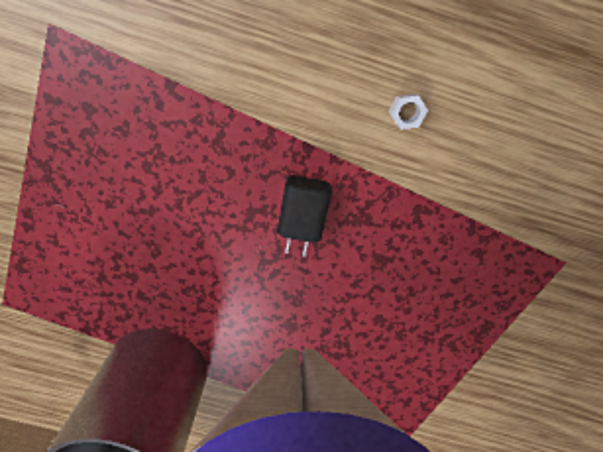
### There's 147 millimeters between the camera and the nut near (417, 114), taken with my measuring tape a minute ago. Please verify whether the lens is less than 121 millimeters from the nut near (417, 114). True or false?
False.

